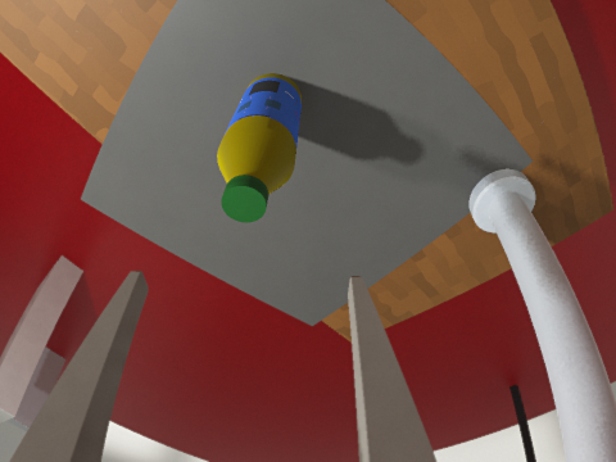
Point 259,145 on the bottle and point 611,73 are 163cm apart.
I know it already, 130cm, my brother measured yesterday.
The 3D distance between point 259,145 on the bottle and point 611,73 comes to 130cm.
